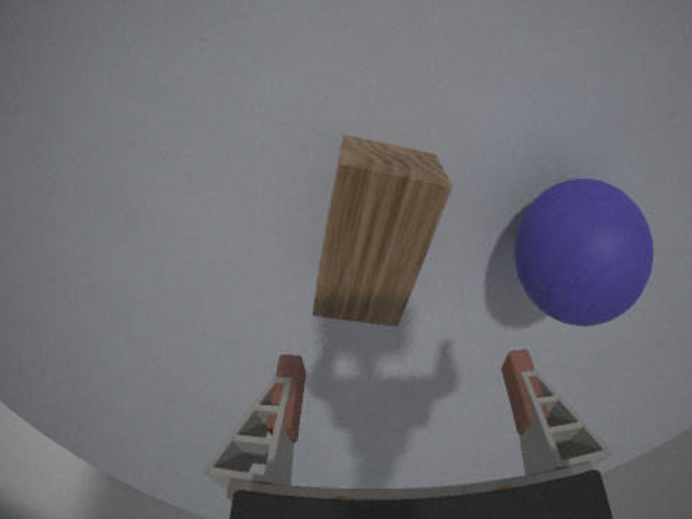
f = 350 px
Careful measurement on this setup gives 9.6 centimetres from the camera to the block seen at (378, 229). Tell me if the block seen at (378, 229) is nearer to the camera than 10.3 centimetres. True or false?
true

